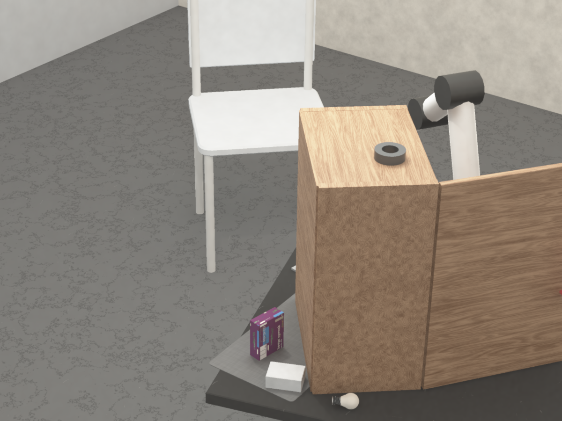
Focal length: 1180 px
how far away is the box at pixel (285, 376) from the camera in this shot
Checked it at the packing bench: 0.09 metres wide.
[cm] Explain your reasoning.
True size = 9.0 cm, as given
Endpoints: (266, 374), (304, 379)
Size in the image = √((304 − 266)² + (379 − 374)²) = 38 px
Depth = focal length × true size / size in the image = 1180 × 9.0 / 38 = 279.5 cm
